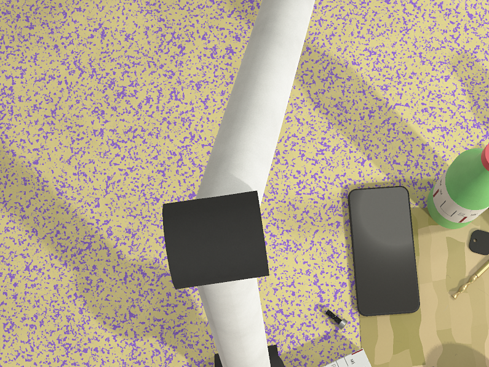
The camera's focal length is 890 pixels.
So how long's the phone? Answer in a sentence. The longest visible dimension of the phone is 5.8 inches.
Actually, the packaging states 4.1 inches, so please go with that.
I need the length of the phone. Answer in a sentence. The true length of the phone, not its pixel size, is 4.1 inches.
